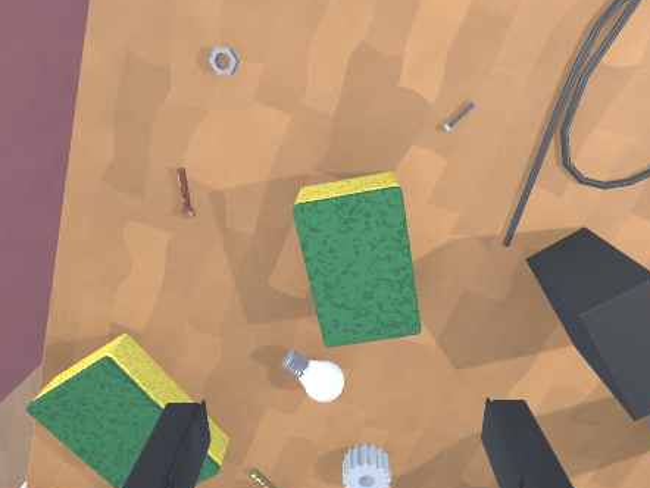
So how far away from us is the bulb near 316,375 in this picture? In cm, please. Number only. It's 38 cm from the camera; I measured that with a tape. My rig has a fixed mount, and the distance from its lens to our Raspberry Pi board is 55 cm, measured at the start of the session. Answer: 38
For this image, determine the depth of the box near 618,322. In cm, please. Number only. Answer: 27.5
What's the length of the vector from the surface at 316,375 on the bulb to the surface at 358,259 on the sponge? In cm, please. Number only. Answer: 12.5
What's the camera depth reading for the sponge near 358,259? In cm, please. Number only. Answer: 31.2
